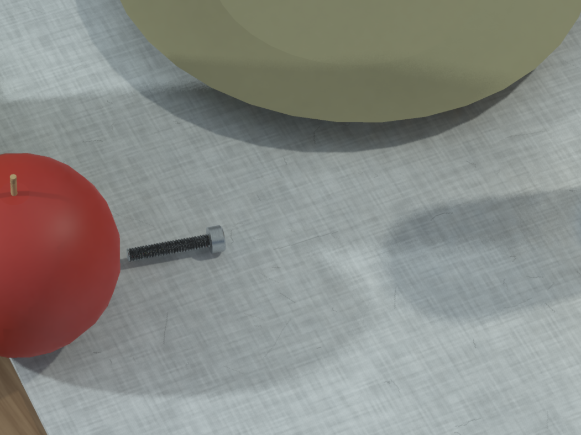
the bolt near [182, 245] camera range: 116.6 cm
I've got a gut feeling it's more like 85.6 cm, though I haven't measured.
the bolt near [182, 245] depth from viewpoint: 116.6 cm
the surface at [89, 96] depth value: 122.8 cm
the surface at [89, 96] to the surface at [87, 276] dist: 15.6 cm
